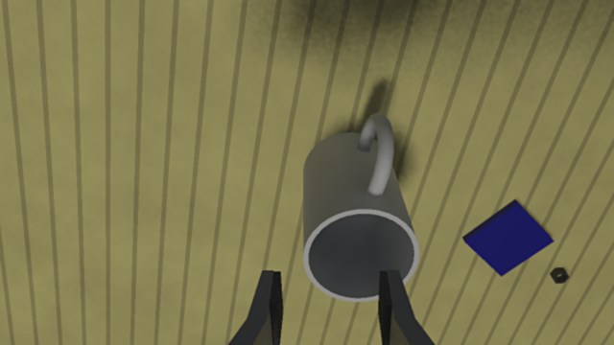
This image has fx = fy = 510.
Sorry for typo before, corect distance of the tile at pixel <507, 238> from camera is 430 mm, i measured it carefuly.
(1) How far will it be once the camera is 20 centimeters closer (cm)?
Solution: 23 centimeters
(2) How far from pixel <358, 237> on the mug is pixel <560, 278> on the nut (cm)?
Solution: ~20.5 centimeters
